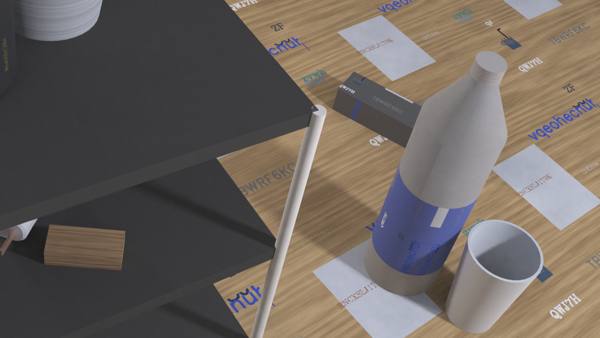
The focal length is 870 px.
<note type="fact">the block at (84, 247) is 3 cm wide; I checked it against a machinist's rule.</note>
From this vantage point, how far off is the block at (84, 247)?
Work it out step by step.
Real size = 3.0 cm, as given
Endpoints: (82, 266), (85, 227)
Size in the image = √((85 − 82)² + (266 − 227)²) = 39 px
Distance = focal length × real size / size in the image = 870 × 3.0 / 39 = 66.9 cm
